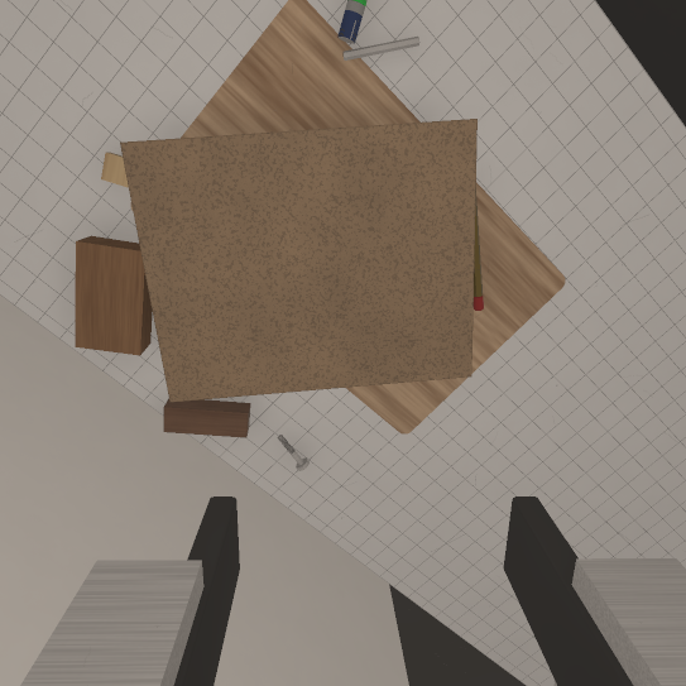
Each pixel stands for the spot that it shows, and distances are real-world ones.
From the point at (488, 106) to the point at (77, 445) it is 0.753 m.
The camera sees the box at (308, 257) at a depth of 0.366 m.
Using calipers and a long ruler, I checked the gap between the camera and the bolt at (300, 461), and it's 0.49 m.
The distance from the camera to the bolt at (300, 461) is 0.49 m.
